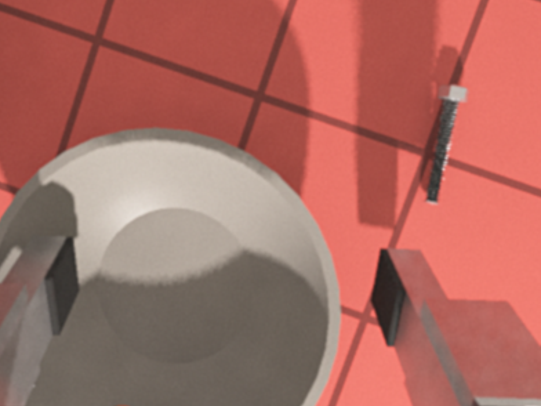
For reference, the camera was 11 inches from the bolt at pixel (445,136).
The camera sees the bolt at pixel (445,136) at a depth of 11 inches.
